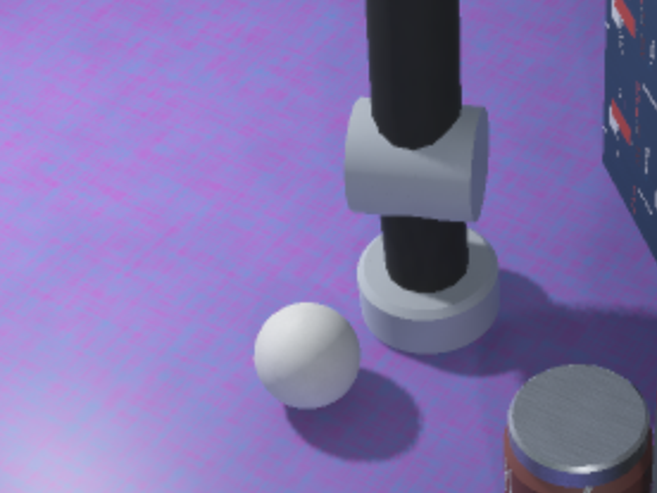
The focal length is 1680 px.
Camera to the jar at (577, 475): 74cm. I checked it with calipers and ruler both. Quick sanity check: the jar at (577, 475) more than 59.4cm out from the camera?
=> yes
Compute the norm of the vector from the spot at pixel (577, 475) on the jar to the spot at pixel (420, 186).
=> 18.2cm
